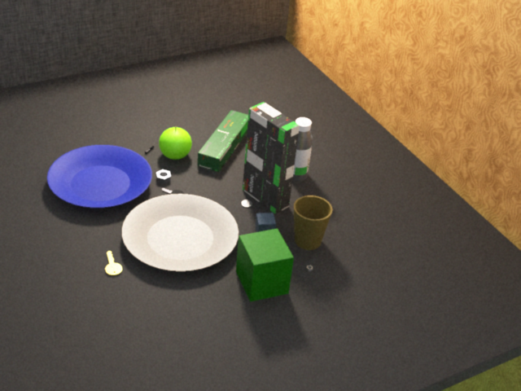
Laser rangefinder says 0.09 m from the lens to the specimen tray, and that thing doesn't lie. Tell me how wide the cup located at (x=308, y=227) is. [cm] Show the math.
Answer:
Distance ≈ 142.0 cm
Edge pixels: (294, 222), (327, 222)
Span in the image = 327 - 294 = 33 px
Focal length ≈ 810 px
Real span = distance × span in the image / focal length = 142.0 × 33 / 810 = 5.8 cm
